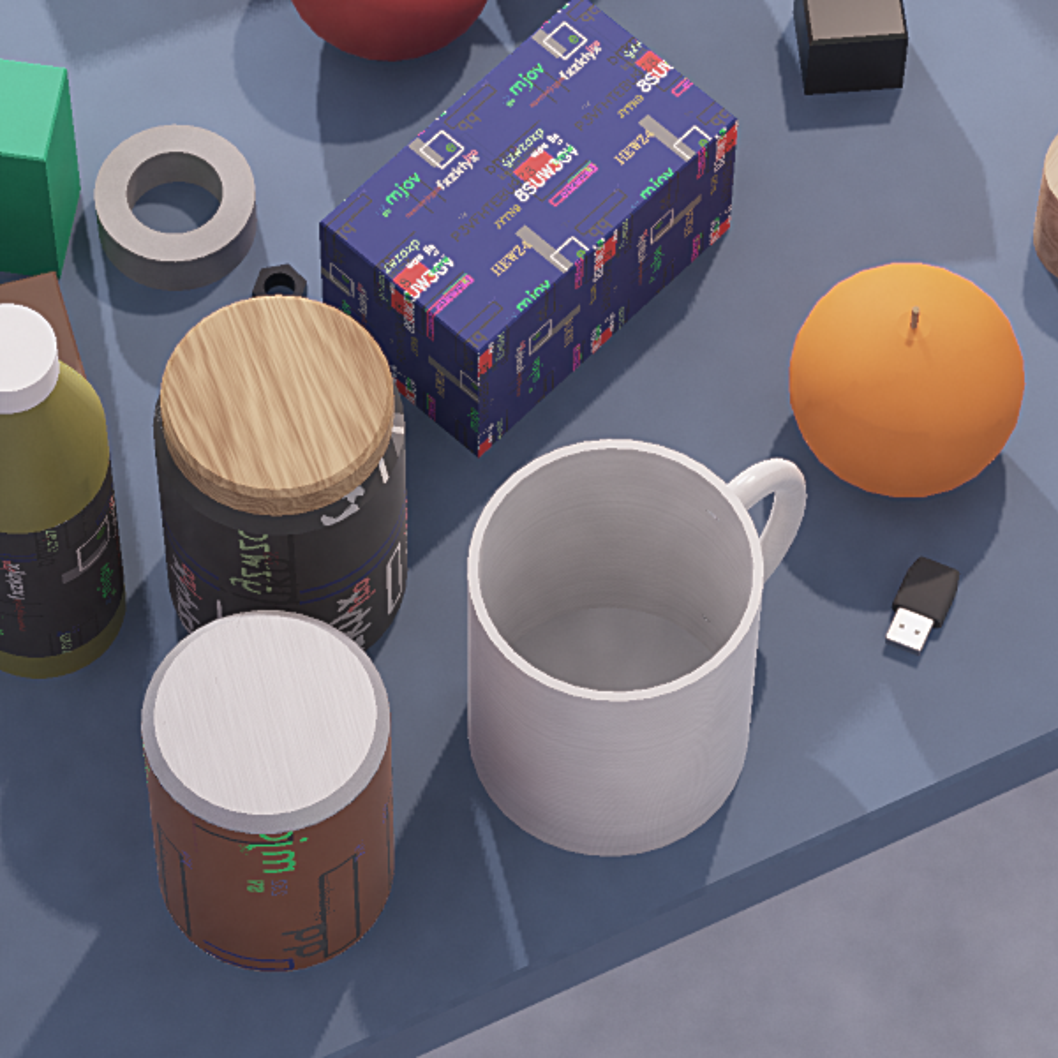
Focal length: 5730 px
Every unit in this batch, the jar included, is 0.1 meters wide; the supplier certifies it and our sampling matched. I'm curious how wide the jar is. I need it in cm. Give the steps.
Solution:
True size = 10.0 cm (as stated)
There's nothing to calculate: the width is 10.0 cm.
